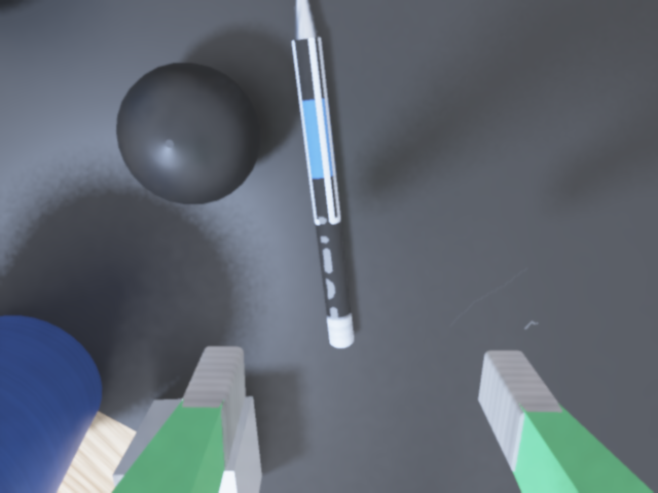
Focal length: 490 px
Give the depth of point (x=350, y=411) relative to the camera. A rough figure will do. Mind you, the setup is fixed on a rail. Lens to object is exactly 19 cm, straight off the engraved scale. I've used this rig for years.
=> 19 cm
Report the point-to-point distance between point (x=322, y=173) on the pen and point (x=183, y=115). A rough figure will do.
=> 5 cm
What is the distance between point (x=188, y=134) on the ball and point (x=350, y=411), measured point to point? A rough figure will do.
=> 12 cm
